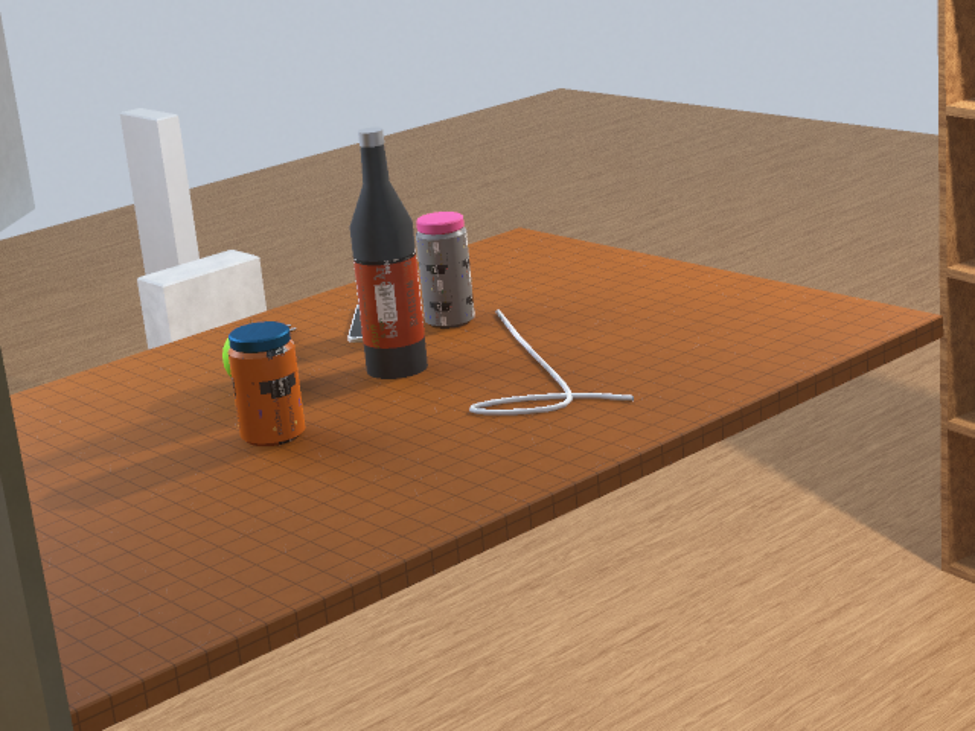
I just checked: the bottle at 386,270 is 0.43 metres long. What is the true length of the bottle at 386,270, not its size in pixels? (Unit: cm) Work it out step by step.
True size = 43.0 cm (as stated)
No estimate is needed, so the answer is 43.0 cm.
